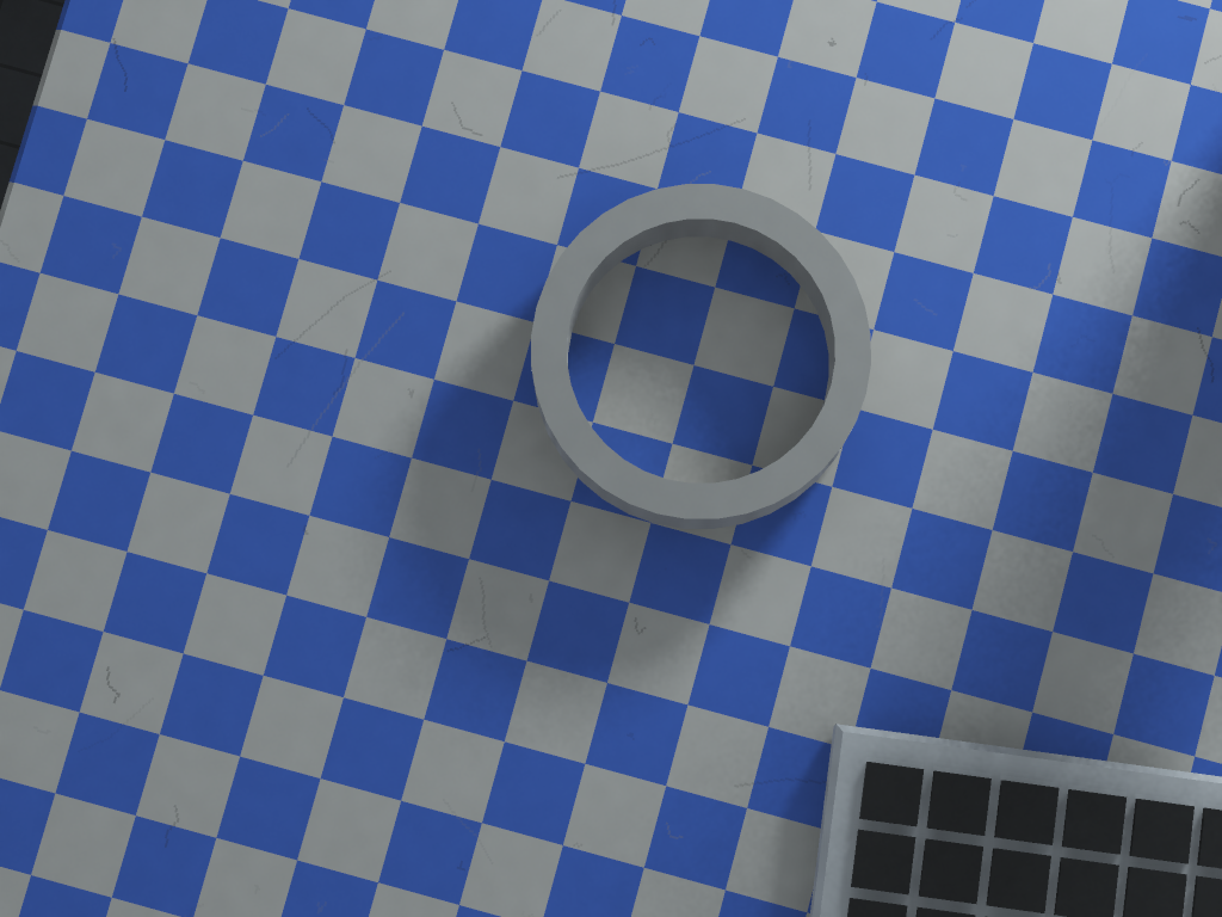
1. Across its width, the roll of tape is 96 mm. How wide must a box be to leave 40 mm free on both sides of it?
176 mm
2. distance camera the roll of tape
About 852 mm
